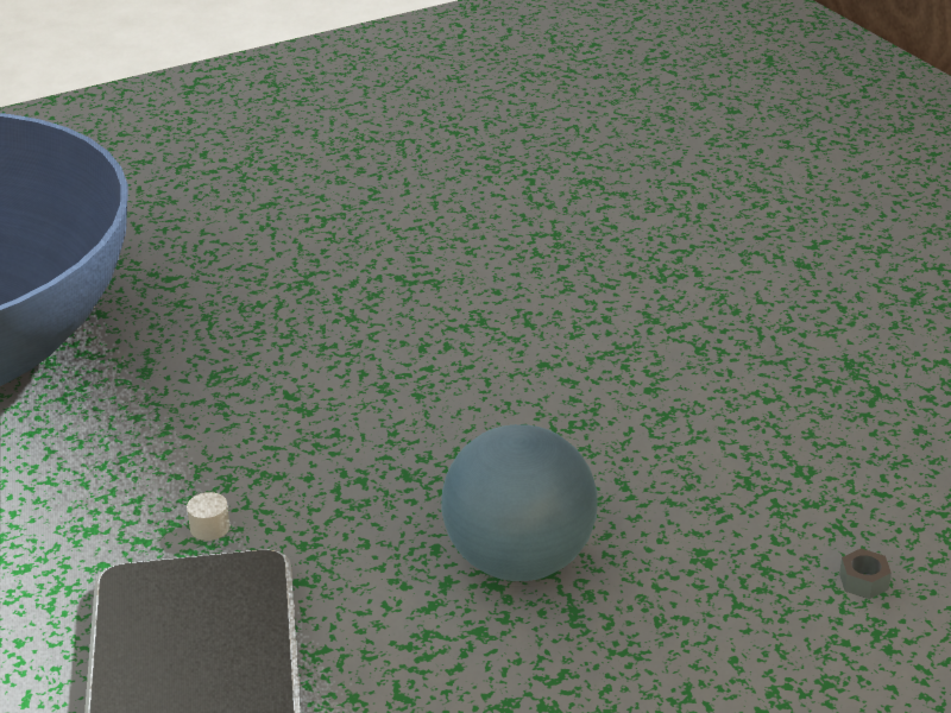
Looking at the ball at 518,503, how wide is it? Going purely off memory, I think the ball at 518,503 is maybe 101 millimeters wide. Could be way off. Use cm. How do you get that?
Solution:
Depth ≈ 60.7 cm
Endpoints: (441, 502), (596, 502)
Apparent size = 596 - 441 = 155 px
Focal length ≈ 1700 px
Actual size = depth · apparent size / focal length = 60.7 · 155 / 1700 = 5.5 cm
